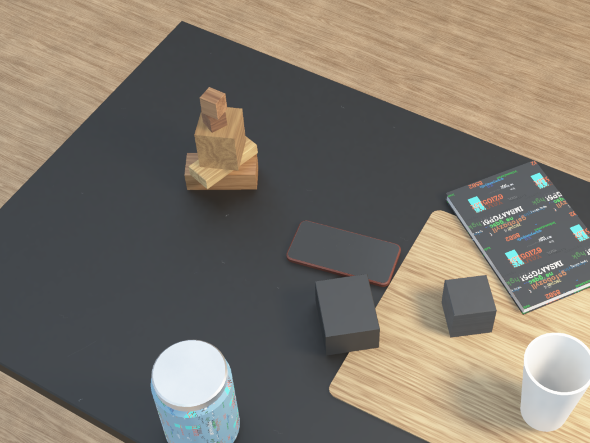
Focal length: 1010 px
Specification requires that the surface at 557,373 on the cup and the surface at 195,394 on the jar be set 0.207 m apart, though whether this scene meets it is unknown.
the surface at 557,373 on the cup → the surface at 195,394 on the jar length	0.42 m.
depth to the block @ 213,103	1.28 m.
